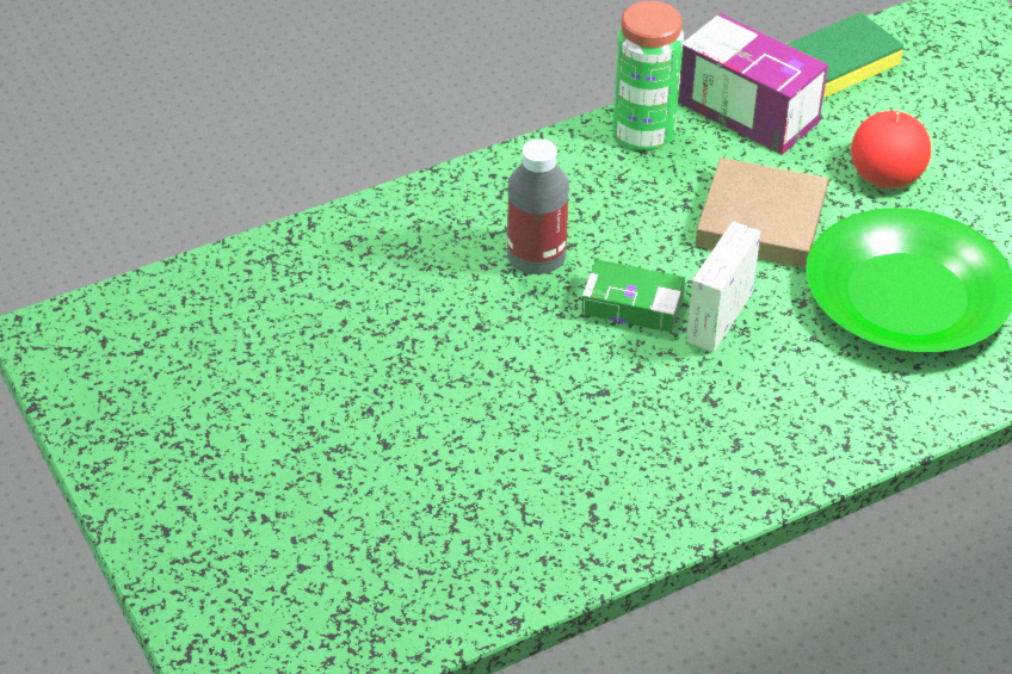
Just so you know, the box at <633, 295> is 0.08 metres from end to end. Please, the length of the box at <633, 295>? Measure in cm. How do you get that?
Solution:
True size ≈ 8.0 cm, as given
Answer: 8.0 cm
